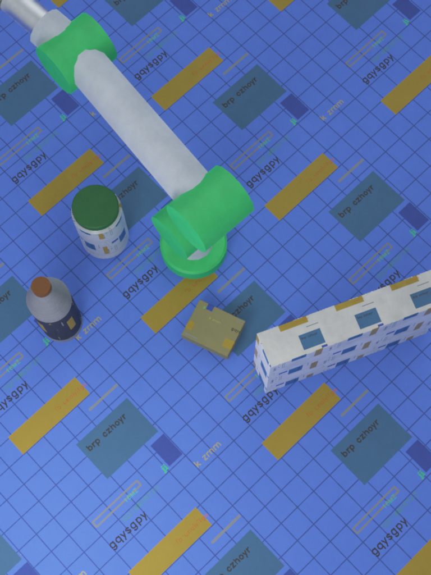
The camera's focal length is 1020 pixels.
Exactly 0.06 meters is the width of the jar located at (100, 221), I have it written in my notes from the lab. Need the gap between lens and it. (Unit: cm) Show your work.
True size = 6.0 cm, as given
Opposite edges: (77, 229), (122, 214)
Size in the image = √((122 - 77)² + (229 - 214)²) = 47 px
Distance = focal length · true size / size in the image = 1020 · 6.0 / 47 = 130.2 cm
